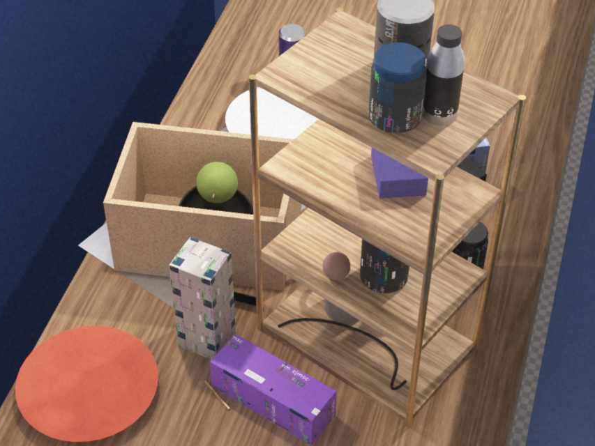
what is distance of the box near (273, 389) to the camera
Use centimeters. 183 cm
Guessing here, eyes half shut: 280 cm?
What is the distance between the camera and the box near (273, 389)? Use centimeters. 183 cm
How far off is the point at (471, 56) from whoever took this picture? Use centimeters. 249 cm
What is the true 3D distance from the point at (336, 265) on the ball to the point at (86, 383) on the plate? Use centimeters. 46 cm
